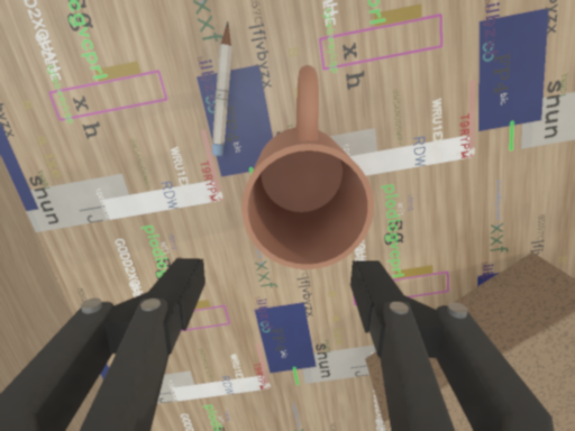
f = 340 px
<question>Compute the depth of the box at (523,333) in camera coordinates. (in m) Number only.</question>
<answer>0.229</answer>
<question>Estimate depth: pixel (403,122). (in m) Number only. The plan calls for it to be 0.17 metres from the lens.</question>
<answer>0.243</answer>
